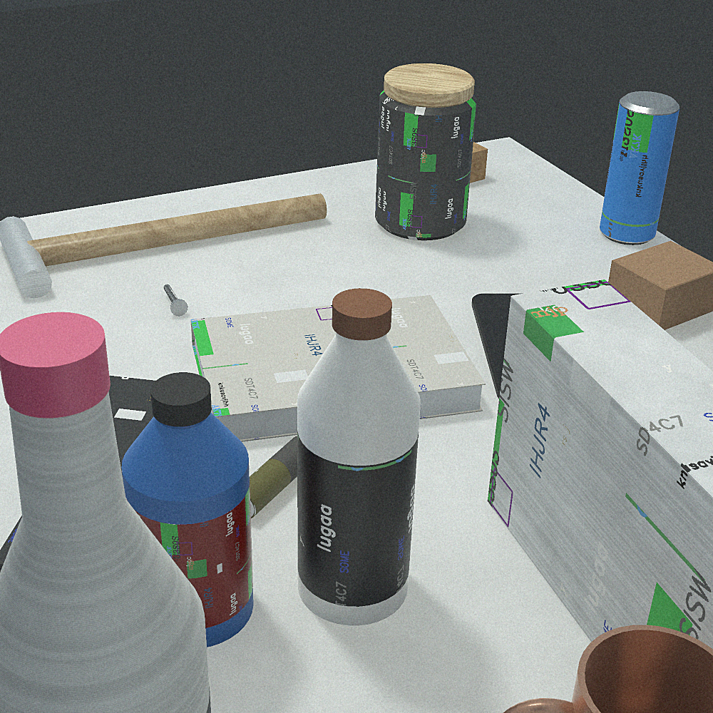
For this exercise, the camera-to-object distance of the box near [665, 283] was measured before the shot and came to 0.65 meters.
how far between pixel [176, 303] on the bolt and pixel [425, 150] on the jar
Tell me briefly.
Straight line: 0.191 meters.
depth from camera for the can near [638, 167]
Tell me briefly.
That's 0.725 meters.
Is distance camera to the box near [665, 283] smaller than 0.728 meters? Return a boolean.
true
